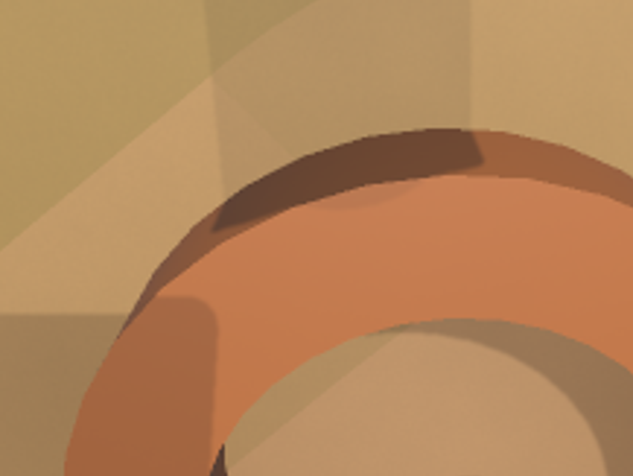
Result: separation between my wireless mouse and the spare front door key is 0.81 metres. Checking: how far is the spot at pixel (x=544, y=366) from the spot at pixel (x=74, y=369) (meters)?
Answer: 0.078
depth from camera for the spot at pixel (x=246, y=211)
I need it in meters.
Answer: 0.121
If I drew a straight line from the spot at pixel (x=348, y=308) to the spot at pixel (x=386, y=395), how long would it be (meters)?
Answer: 0.037
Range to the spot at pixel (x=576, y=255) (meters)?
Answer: 0.111
